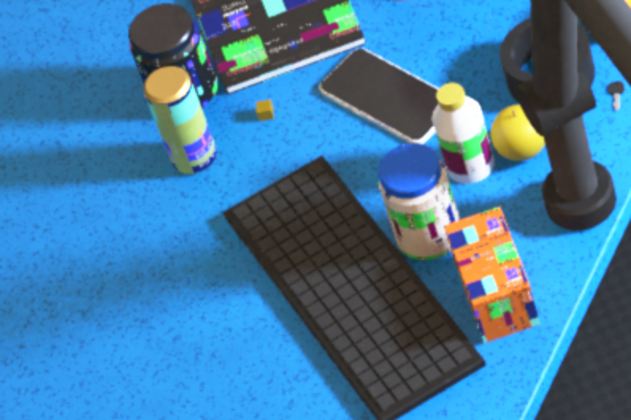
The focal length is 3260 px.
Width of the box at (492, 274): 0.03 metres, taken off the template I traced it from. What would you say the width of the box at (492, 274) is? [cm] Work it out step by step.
Actual span ≈ 3.0 cm (given)
No estimate is needed, so the answer is 3.0 cm.
